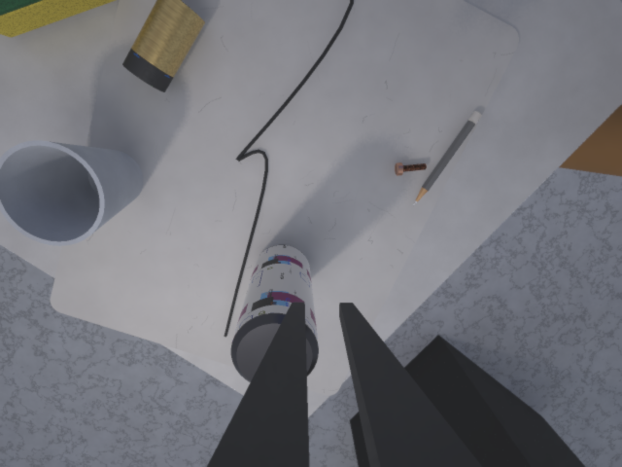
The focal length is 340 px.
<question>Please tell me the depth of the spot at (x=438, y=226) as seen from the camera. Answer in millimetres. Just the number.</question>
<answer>330</answer>
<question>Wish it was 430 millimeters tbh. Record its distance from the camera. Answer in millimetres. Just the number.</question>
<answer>330</answer>
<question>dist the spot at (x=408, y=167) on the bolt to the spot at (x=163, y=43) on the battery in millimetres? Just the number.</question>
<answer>213</answer>
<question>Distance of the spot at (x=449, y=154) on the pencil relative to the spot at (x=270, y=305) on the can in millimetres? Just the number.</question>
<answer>206</answer>
